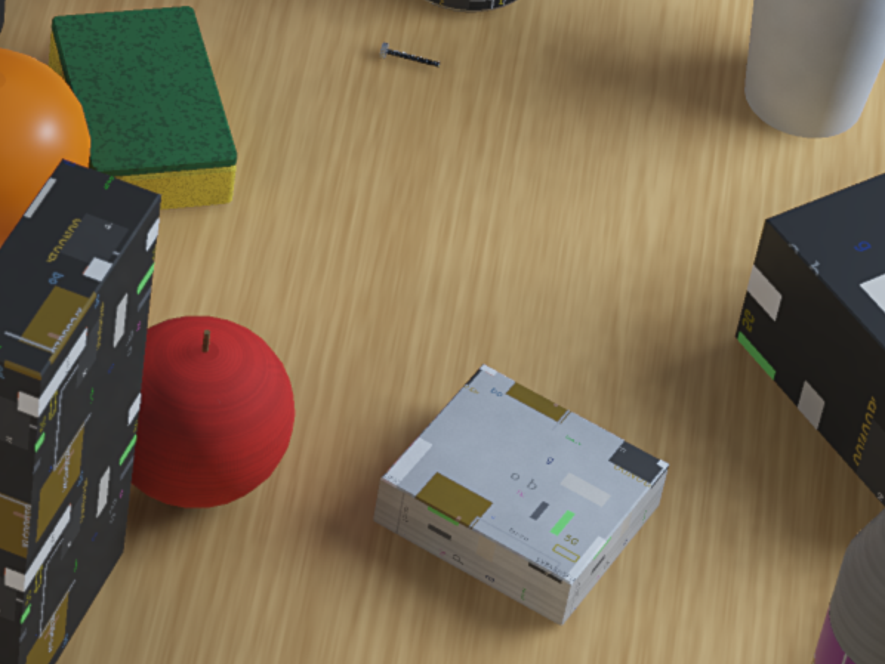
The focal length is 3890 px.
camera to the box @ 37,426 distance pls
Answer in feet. 4.3
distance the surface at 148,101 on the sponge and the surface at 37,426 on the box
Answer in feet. 1.1
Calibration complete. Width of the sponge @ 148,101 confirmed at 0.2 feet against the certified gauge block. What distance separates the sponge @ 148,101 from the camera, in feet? 5.5
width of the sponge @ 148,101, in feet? 0.2
